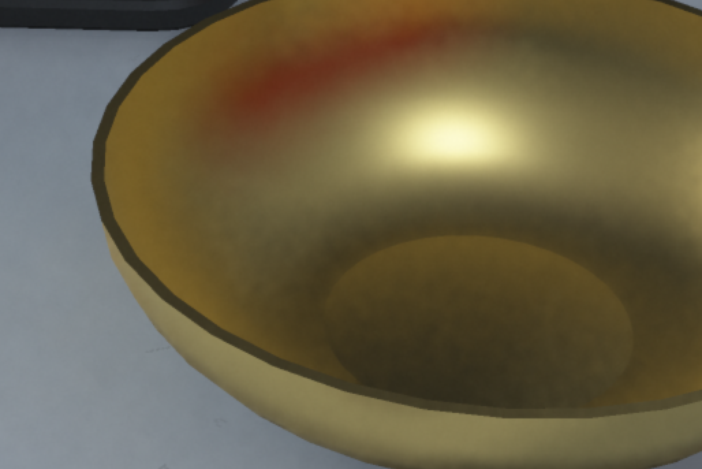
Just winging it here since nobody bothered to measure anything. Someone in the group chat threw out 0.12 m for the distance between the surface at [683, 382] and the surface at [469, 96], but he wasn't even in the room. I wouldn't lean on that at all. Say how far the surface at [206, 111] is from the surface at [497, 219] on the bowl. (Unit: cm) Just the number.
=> 7.8
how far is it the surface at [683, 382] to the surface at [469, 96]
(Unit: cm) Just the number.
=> 10.6
